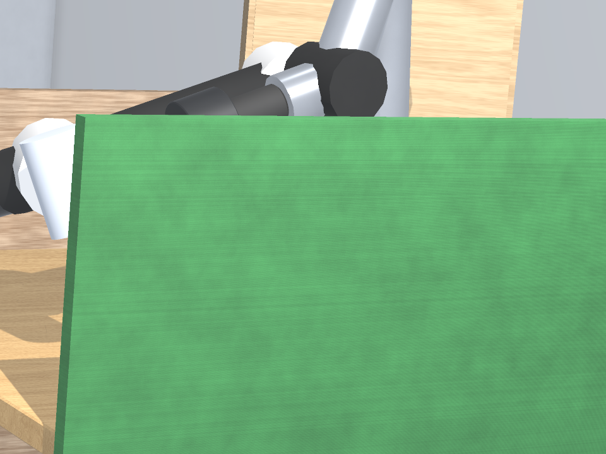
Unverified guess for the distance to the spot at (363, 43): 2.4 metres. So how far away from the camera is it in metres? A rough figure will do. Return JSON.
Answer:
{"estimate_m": 2.5}
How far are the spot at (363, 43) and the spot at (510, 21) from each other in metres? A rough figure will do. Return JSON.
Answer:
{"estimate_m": 0.5}
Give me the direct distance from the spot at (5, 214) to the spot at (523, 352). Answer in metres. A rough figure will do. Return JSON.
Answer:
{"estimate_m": 0.6}
